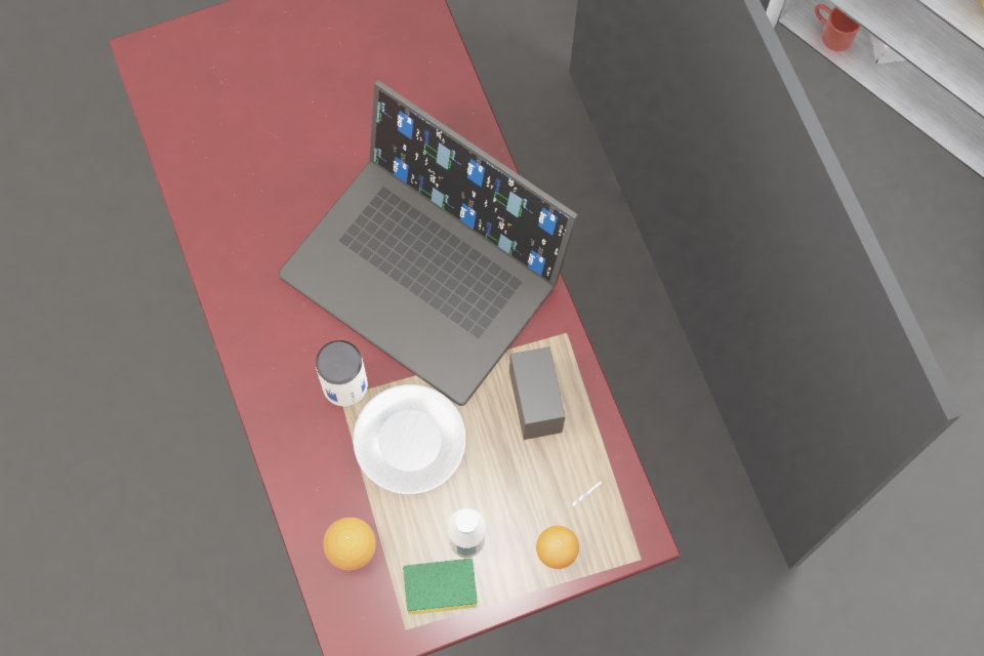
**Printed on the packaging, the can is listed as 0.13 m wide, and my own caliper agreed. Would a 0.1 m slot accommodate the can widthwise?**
no

